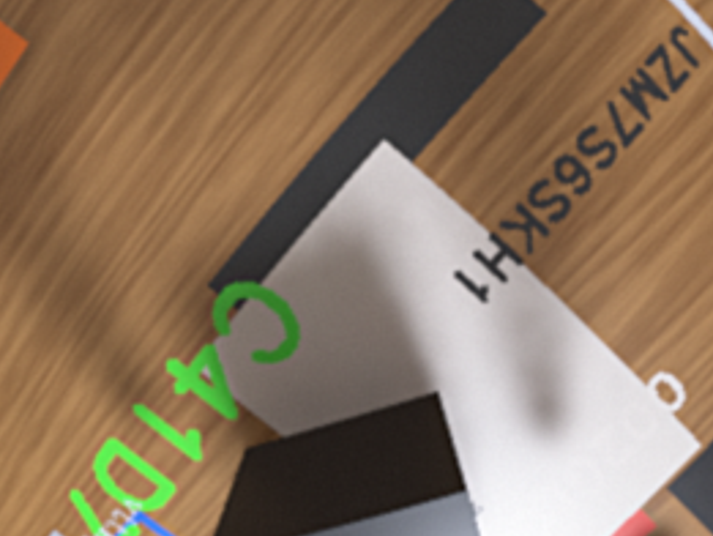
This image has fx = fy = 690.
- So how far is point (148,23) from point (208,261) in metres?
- The distance is about 0.064 m.
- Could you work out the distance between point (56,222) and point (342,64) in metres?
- About 0.086 m apart.
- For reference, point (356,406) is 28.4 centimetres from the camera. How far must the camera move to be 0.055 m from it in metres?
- That would be 0.229 m.
